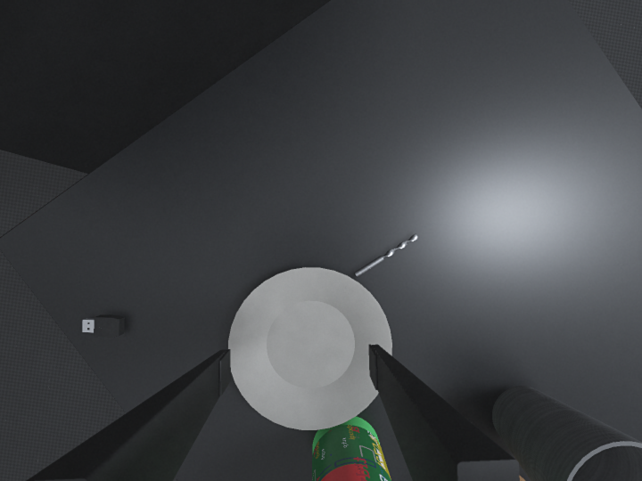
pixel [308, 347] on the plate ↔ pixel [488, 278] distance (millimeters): 188
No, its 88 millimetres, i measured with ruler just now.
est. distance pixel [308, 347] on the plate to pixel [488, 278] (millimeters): 88
